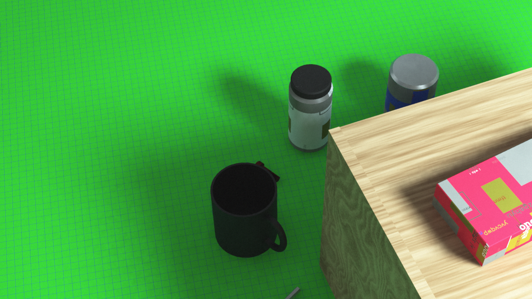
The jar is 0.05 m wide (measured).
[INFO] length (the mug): 0.11 m
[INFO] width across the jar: 0.05 m
